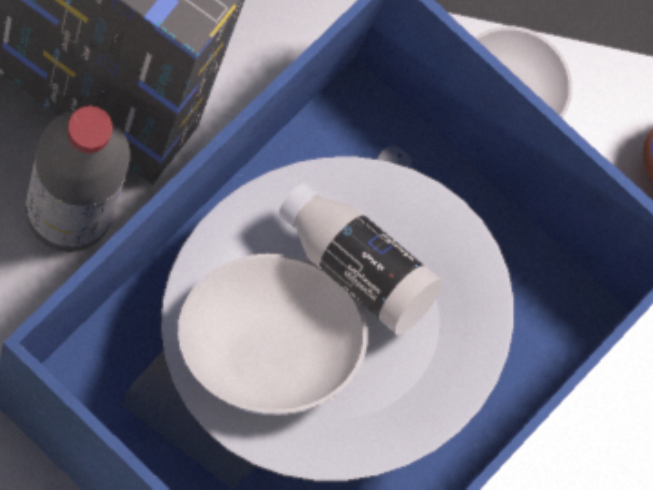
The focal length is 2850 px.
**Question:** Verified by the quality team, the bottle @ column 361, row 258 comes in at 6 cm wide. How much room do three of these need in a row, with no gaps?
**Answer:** 18 cm

